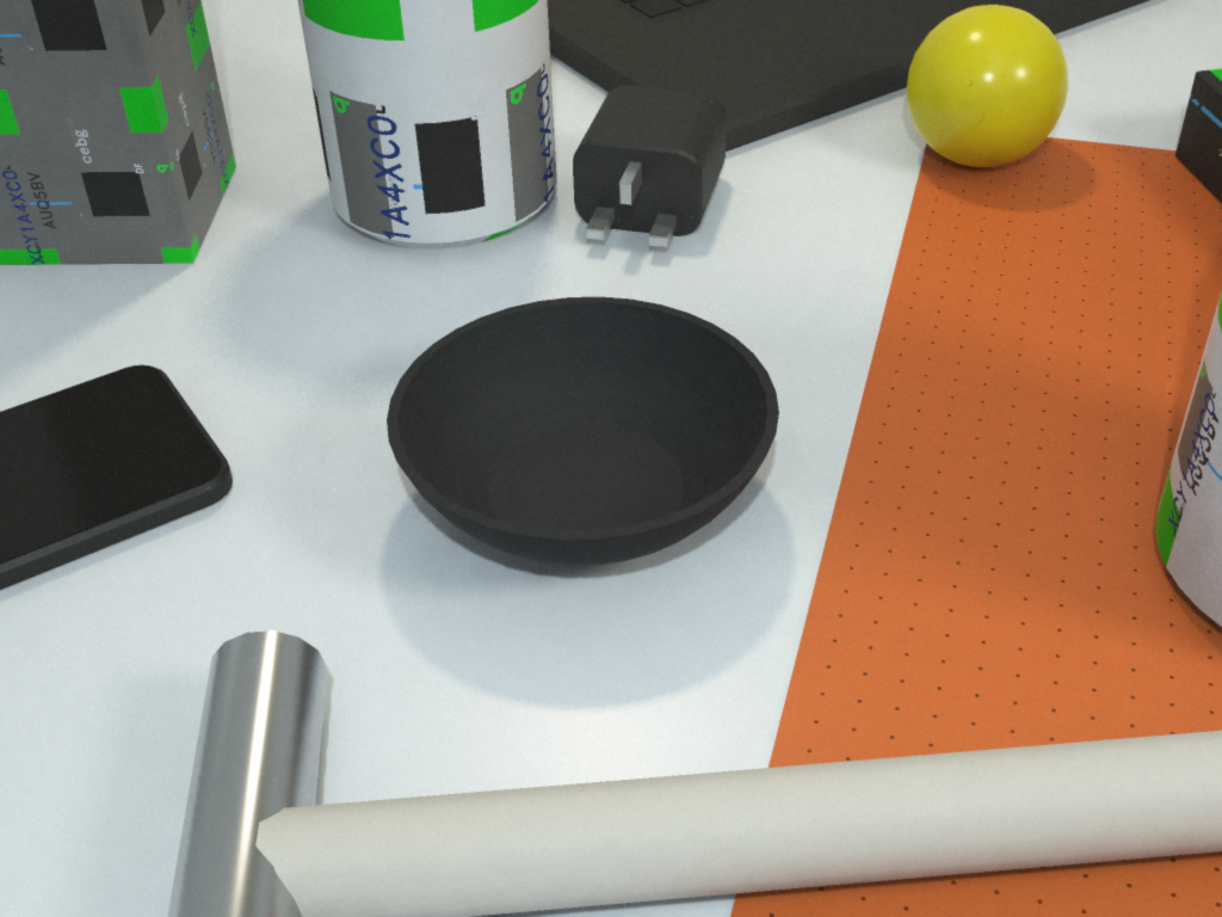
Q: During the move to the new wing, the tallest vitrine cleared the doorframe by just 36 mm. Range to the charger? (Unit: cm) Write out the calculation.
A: Real span ≈ 5.2 cm
Endpoints: (573, 159), (719, 173)
Span in pixels = √((719 − 573)² + (173 − 159)²) = 147 px
Focal length ≈ 1460 px
Depth = focal length × real span / span in pixels = 1460 × 5.2 / 147 = 51.6 cm
